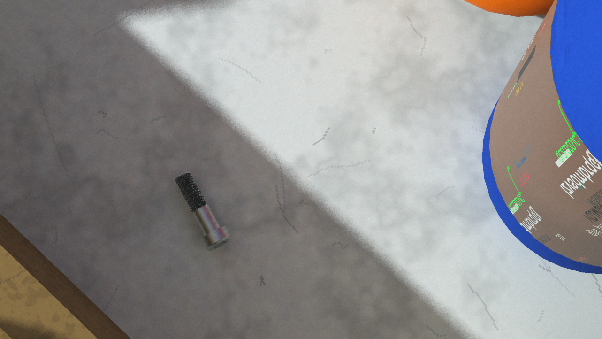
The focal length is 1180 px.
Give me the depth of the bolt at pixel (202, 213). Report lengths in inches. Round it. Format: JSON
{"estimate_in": 13}
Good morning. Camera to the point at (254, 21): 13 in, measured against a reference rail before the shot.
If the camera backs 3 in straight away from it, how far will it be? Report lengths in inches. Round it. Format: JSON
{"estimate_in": 16}
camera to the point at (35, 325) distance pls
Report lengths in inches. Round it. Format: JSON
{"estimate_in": 9}
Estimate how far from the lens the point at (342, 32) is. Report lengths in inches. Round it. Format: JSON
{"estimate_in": 13}
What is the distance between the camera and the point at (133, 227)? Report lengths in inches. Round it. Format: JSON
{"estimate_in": 13}
